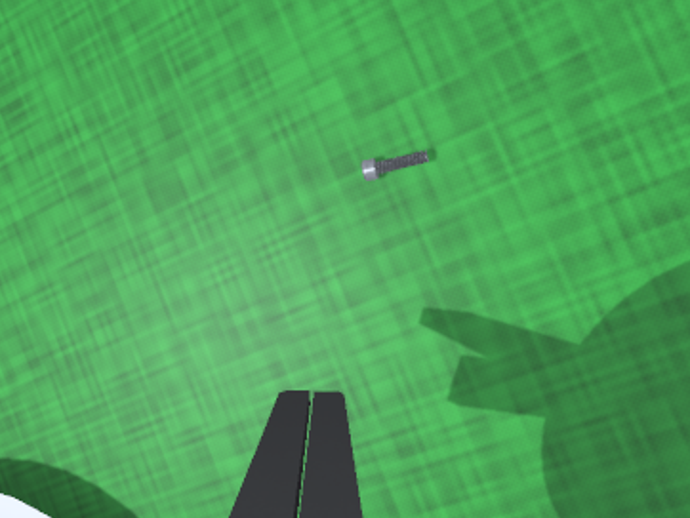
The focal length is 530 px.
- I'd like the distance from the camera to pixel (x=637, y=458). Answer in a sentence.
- Pixel (x=637, y=458) sits 0.148 m from the camera.
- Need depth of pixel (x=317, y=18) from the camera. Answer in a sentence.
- The camera depth at pixel (x=317, y=18) is 0.16 m.
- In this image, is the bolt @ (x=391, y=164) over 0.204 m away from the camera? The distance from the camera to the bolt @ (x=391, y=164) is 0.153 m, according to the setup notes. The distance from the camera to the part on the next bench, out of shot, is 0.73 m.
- Nope.
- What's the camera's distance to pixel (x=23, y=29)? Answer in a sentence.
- Pixel (x=23, y=29) is at a depth of 0.186 m.
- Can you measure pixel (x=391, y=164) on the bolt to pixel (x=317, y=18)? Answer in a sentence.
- The Euclidean distance from pixel (x=391, y=164) on the bolt to pixel (x=317, y=18) measures 0.052 m.
